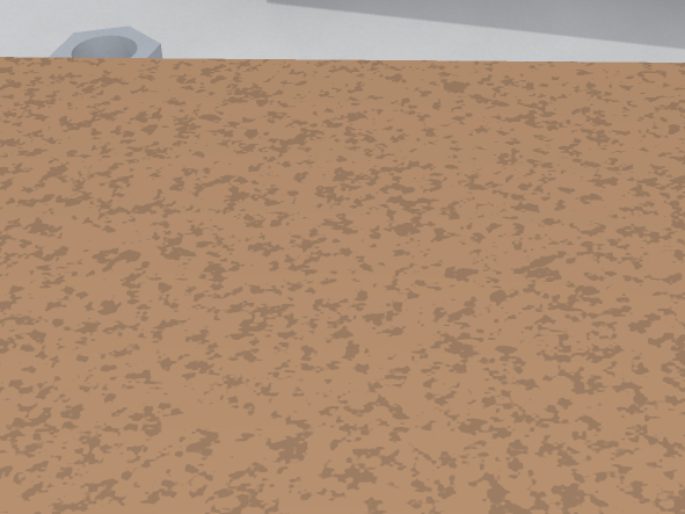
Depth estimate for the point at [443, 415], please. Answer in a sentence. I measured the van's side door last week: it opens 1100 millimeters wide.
Its depth is about 161 millimeters.
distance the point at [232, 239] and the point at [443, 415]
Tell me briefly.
Close to 35 millimeters.
